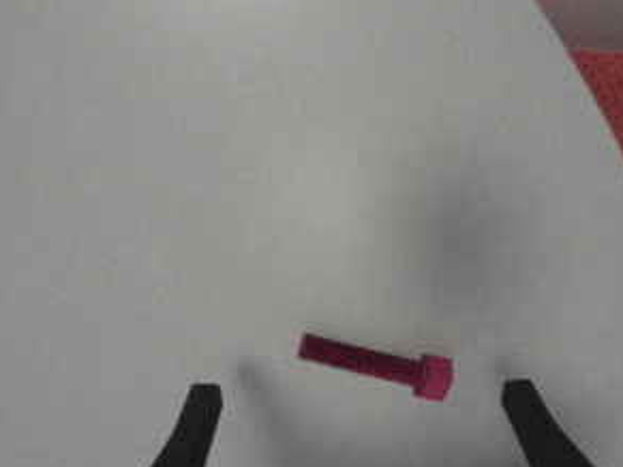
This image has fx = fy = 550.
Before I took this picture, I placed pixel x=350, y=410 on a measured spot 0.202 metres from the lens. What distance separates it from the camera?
0.202 metres
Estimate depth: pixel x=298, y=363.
0.196 metres
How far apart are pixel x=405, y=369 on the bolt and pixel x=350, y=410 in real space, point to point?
0.033 metres
